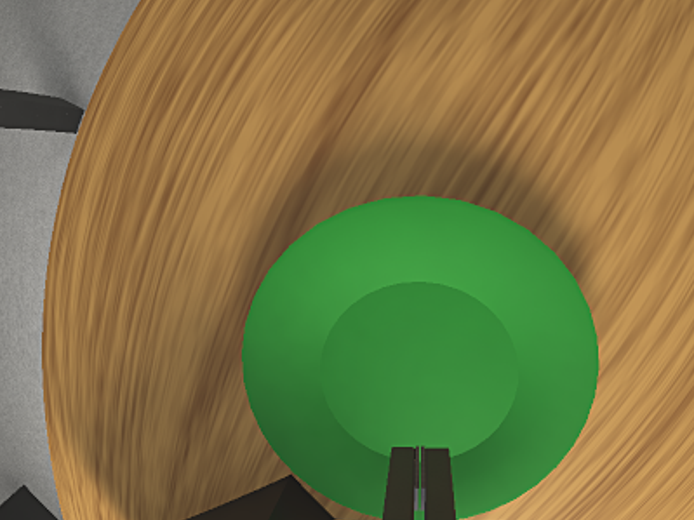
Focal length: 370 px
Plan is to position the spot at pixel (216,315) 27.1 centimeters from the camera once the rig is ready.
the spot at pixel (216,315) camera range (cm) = 20.6
